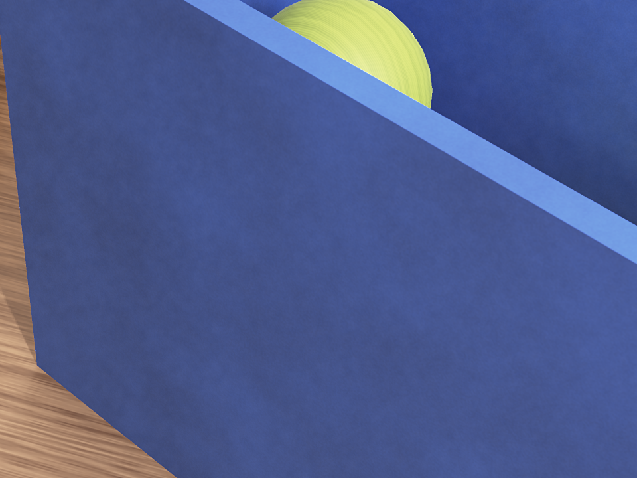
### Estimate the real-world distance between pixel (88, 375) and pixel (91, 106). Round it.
14 centimeters

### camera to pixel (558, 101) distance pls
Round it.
52 centimeters

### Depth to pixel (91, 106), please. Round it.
39 centimeters

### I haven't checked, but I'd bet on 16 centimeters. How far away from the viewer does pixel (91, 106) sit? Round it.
39 centimeters

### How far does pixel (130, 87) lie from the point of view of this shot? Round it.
37 centimeters

